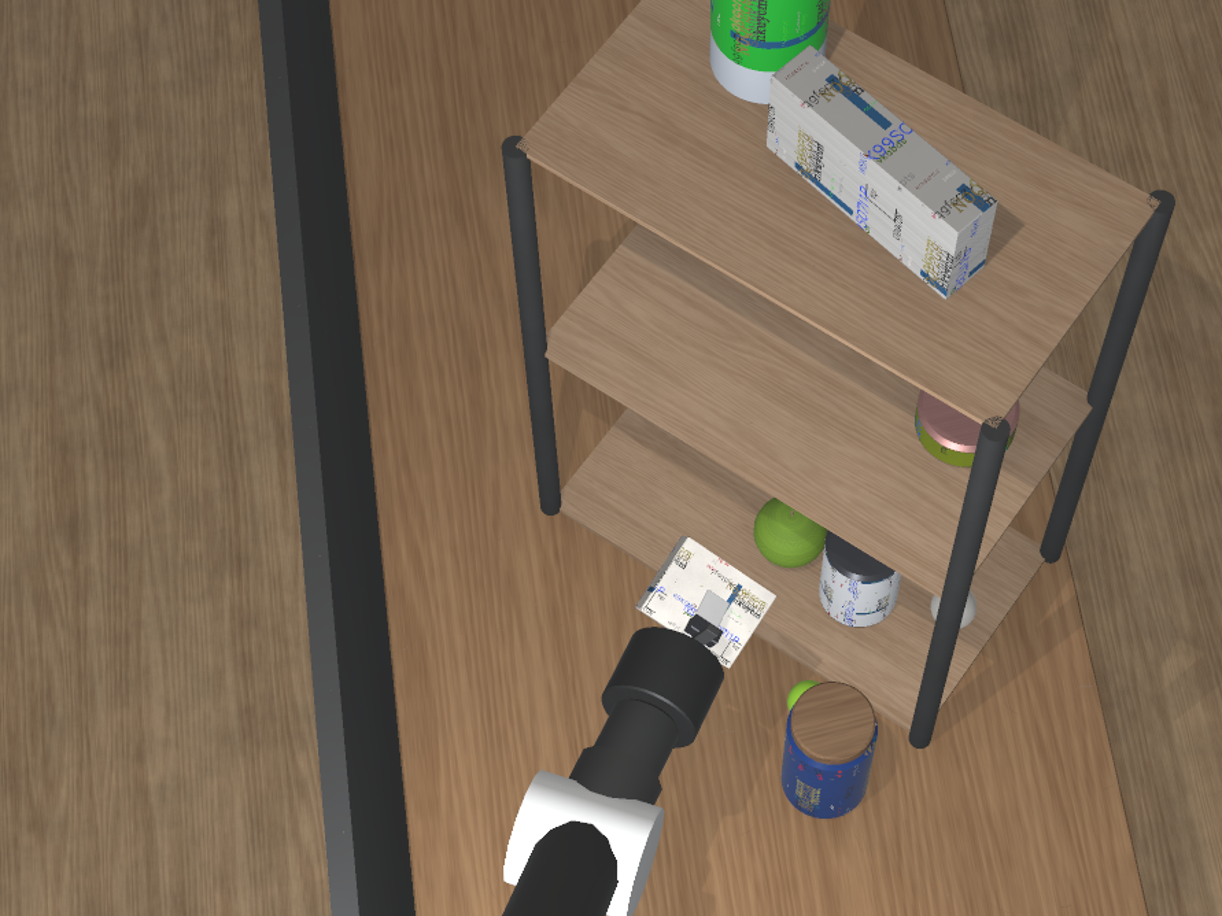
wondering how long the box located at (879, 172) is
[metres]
0.2 metres
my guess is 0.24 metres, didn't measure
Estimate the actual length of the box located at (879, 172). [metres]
0.2 metres
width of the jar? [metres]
0.08 metres
